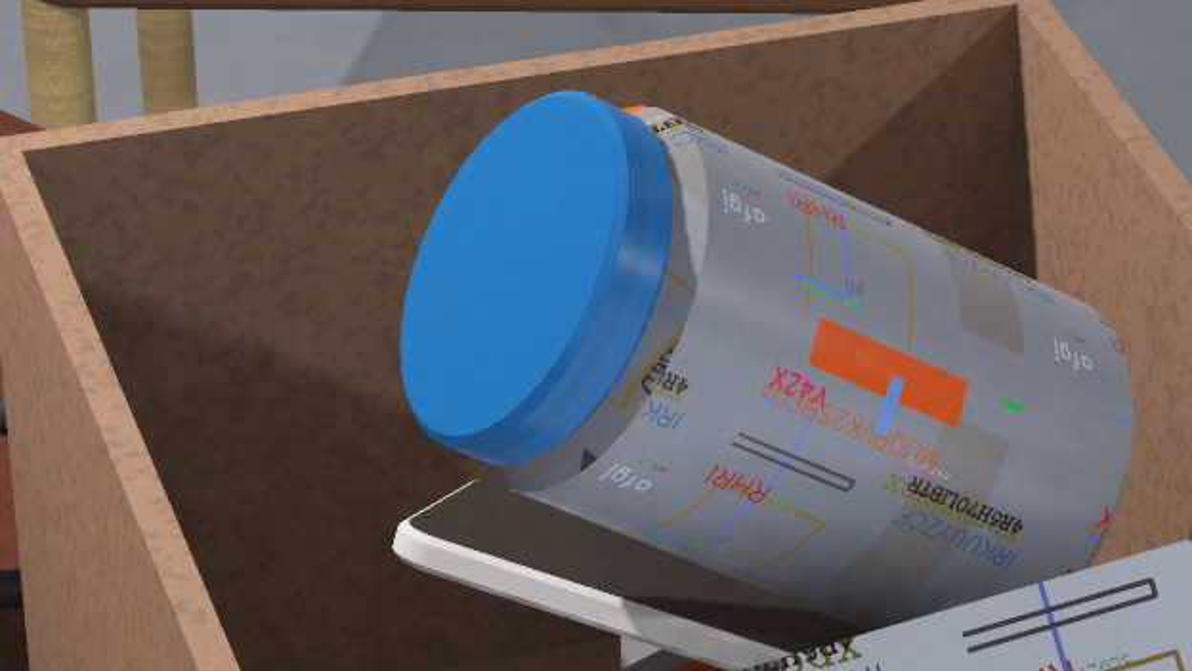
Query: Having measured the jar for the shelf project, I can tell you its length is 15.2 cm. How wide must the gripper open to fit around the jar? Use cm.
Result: 8
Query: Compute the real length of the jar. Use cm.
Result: 15.2
